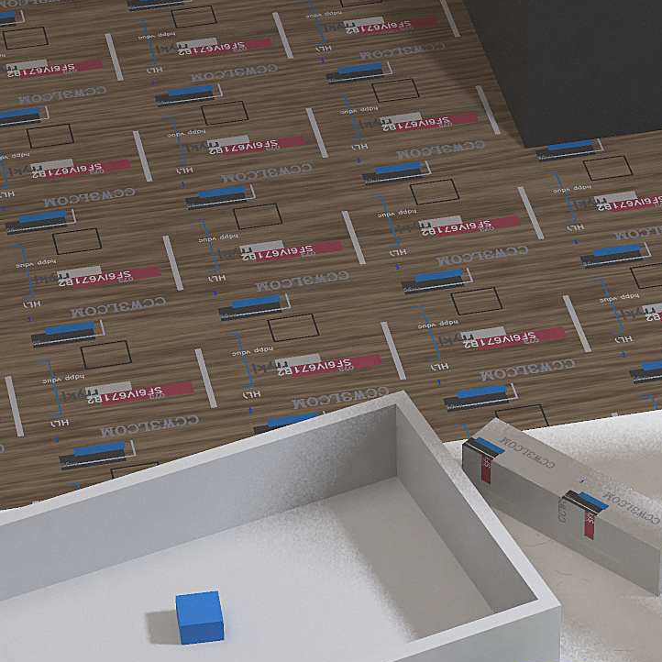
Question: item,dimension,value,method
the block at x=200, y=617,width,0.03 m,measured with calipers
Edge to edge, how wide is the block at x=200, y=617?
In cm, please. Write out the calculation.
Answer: Actual size = 3.0 cm (as stated)
So the width is 3.0 cm.
